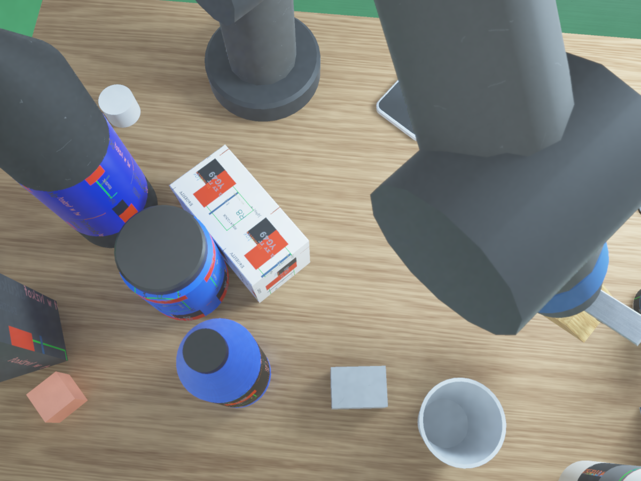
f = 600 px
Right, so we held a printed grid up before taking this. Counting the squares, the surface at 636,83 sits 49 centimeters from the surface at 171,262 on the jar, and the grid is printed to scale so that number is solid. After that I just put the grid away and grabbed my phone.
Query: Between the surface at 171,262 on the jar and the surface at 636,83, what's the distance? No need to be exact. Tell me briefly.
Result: Straight line: 49 centimeters.
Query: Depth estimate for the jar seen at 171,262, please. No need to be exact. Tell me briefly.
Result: The depth is 43 centimeters.
